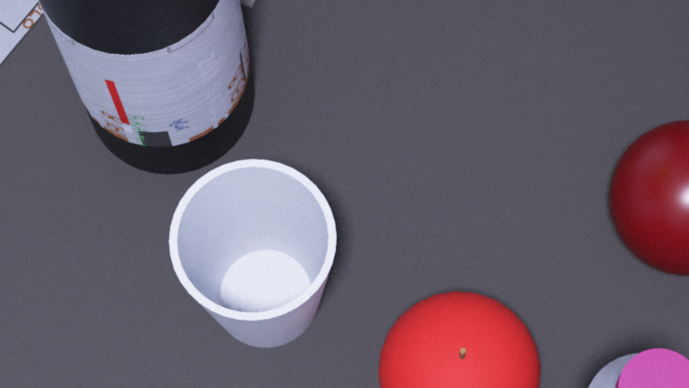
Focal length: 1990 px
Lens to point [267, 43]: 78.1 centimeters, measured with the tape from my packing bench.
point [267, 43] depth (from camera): 78.1 centimeters
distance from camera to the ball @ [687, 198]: 70.1 centimeters
